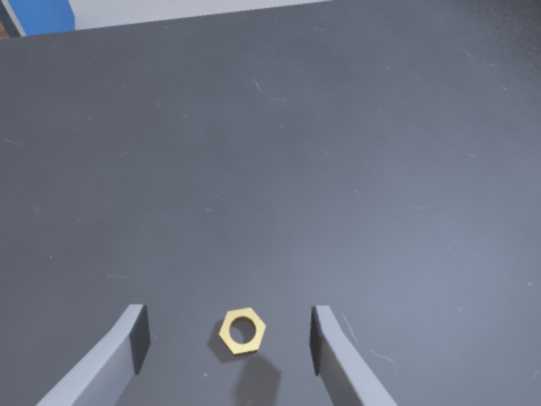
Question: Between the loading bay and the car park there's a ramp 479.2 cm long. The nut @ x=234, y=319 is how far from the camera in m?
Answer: 0.176 m

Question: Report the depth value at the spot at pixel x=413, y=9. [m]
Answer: 0.338 m

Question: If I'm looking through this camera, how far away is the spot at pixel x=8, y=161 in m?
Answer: 0.221 m

